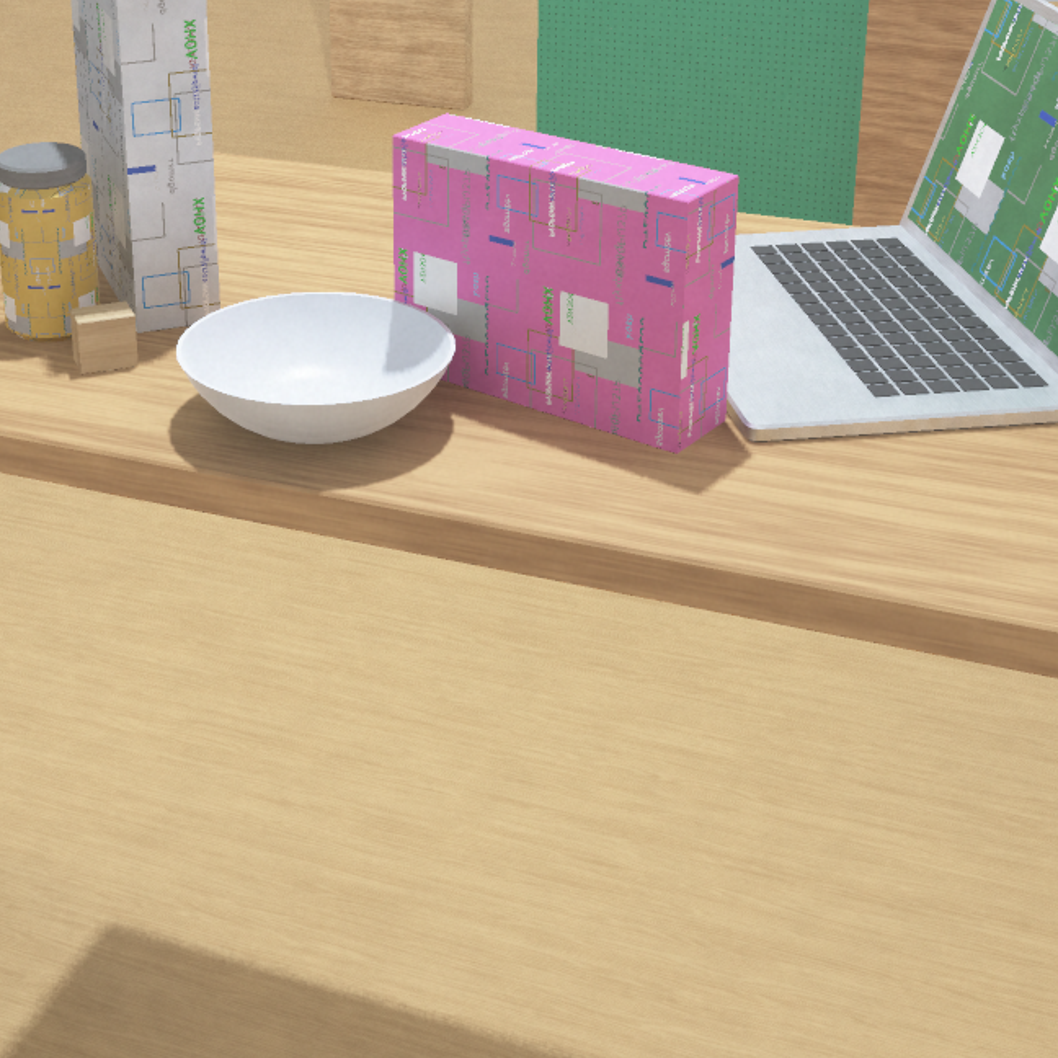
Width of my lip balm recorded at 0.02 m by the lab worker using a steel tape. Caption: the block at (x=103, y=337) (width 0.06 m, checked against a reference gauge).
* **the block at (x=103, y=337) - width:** 0.06 m
